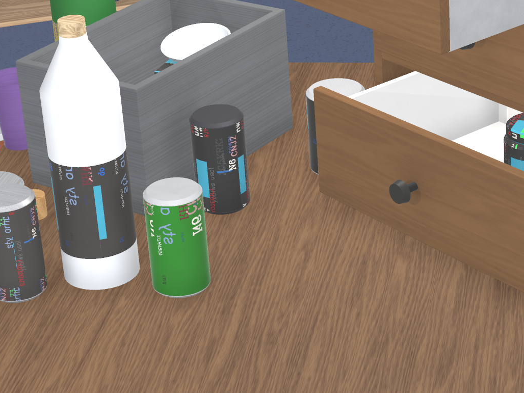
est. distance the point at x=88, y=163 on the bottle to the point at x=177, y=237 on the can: 13 cm
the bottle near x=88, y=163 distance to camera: 186 cm
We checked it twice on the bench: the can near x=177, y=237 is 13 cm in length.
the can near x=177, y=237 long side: 13 cm
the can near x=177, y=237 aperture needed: 6 cm
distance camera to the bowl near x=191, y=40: 220 cm
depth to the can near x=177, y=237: 181 cm
